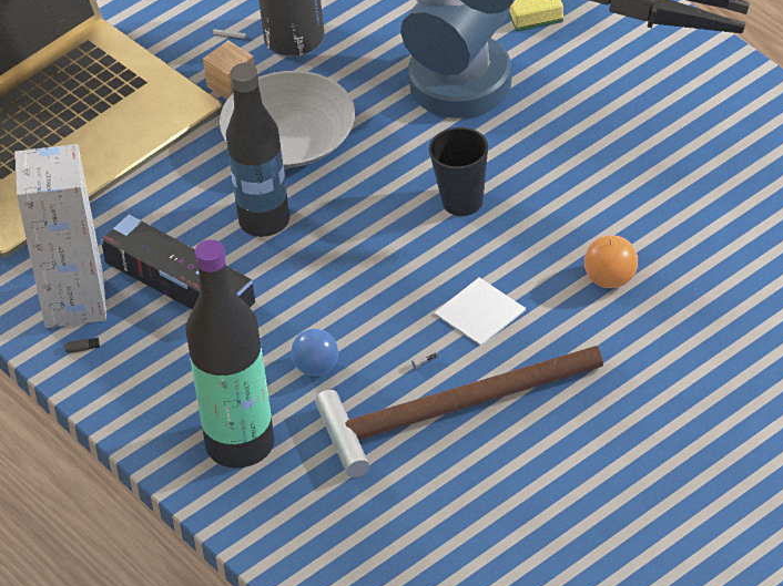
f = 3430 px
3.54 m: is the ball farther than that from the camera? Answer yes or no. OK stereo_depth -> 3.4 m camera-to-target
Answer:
no
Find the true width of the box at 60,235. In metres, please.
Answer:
about 0.07 m
